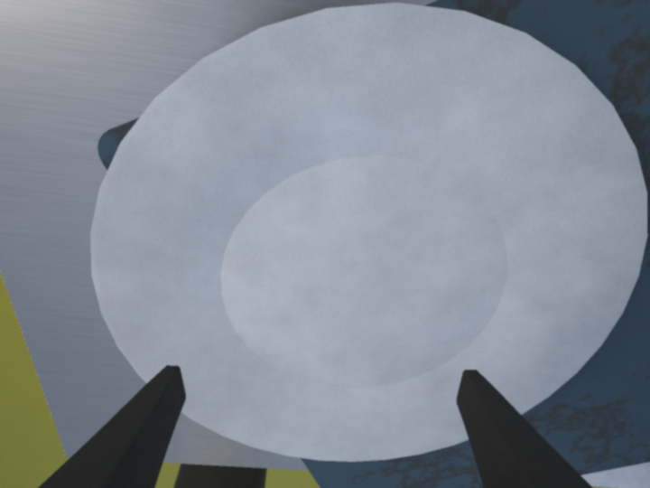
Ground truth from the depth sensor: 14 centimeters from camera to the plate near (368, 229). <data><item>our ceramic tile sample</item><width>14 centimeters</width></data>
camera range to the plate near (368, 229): 14 centimeters.
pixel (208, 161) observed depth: 11.9 centimeters.
